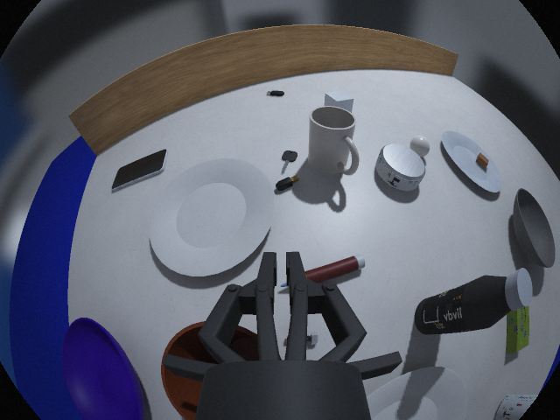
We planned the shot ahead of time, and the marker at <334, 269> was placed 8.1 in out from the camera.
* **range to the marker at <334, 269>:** 8.1 in
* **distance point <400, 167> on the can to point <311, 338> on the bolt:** 10.3 in
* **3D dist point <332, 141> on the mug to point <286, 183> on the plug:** 3.5 in
